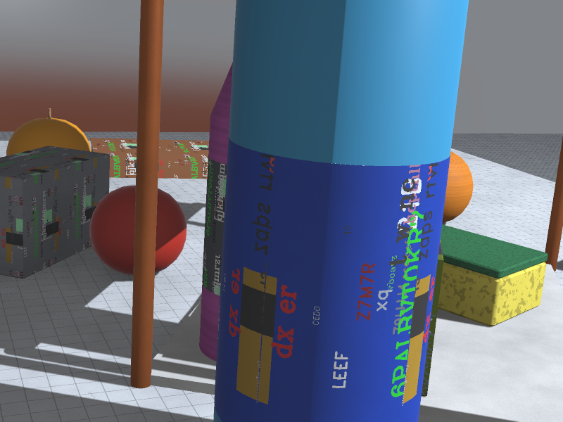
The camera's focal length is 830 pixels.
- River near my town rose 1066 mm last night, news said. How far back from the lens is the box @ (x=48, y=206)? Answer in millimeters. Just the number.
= 621
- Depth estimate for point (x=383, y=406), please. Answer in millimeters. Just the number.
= 321
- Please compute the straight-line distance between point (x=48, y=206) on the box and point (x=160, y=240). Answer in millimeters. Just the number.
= 92
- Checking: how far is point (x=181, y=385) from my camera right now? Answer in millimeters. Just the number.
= 453
